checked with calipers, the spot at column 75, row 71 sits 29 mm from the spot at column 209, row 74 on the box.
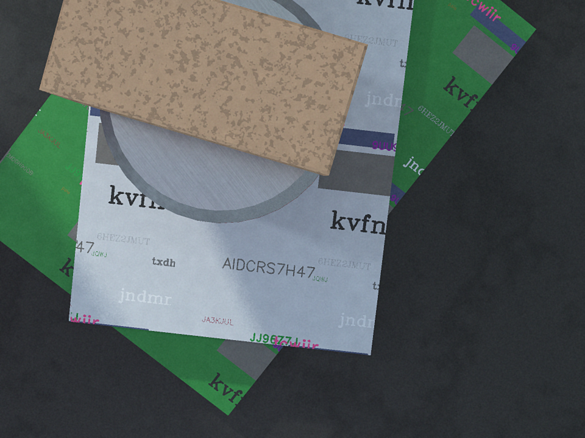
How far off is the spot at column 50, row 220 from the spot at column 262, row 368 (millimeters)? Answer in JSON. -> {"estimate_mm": 107}
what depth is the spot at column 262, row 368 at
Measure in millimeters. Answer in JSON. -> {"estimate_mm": 291}
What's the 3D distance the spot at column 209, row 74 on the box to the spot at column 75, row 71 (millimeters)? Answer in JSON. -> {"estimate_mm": 29}
